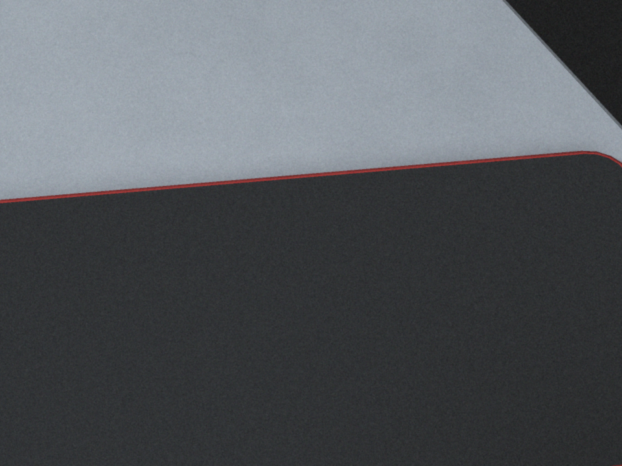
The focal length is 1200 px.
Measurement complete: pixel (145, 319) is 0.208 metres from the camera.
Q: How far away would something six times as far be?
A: 1.248 metres
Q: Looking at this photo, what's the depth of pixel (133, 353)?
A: About 0.205 metres
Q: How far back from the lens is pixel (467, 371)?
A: About 0.202 metres
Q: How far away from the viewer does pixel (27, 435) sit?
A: About 0.198 metres
